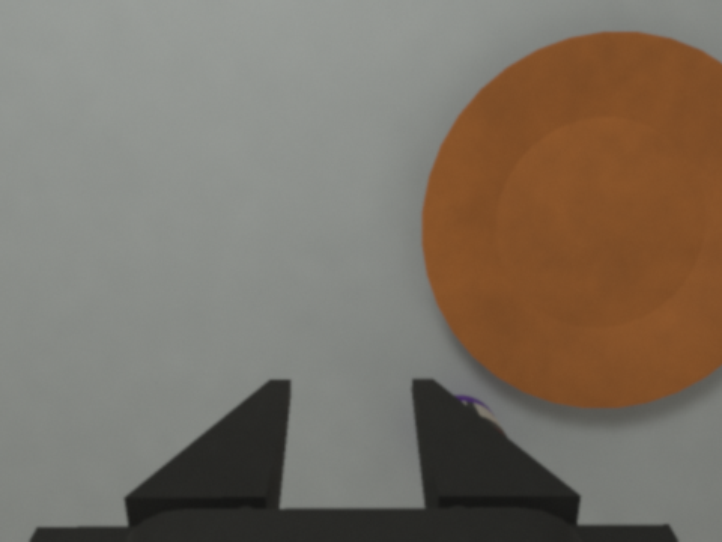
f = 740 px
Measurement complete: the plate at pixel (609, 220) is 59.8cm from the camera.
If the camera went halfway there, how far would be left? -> 29.9cm
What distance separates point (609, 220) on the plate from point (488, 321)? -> about 12.7cm
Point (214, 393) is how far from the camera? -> about 61.4cm
